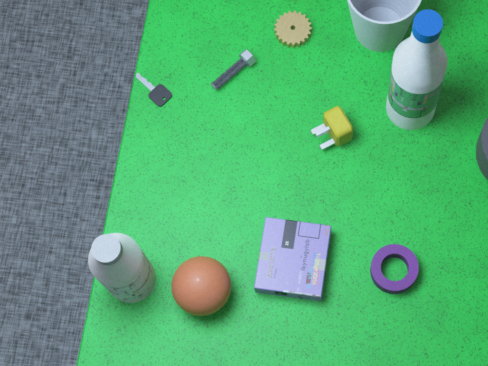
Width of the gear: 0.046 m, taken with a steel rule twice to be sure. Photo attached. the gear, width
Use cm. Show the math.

Real size = 4.6 cm (from the question)
No estimate is needed, so the answer is 4.6 cm.
